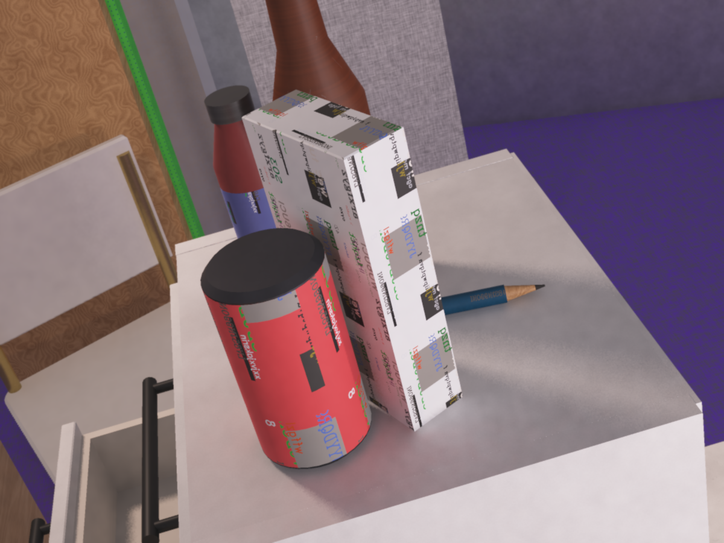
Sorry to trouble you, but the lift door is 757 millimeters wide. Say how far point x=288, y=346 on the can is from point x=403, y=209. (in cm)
approximately 9 cm

